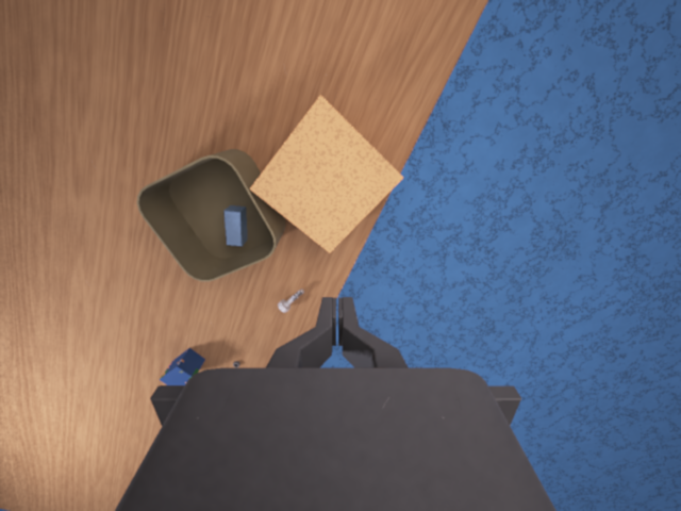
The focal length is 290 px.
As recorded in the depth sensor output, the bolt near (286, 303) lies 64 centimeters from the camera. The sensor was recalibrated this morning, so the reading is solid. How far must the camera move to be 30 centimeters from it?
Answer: 34 centimeters
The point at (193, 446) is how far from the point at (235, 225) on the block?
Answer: 49.8 centimeters
